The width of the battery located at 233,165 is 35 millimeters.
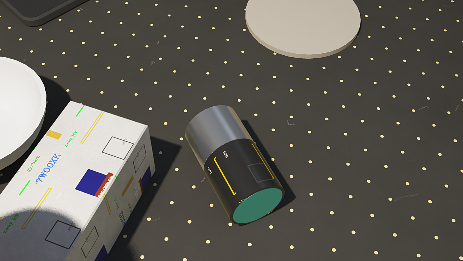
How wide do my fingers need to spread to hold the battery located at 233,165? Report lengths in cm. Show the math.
Physical size: about 3.5 cm (your figure)
There's nothing to calculate: the width is 3.5 cm.
